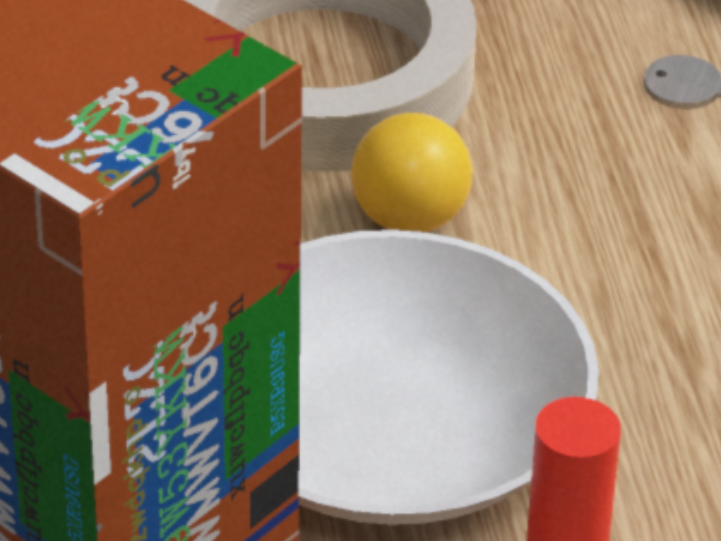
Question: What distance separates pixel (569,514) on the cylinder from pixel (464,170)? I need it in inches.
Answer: That's roughly 7 inches.

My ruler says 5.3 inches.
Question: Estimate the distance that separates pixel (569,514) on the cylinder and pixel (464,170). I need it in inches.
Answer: 5.3 inches, going by the figure you gave.

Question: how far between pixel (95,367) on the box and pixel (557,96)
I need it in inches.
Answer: 11.6 inches

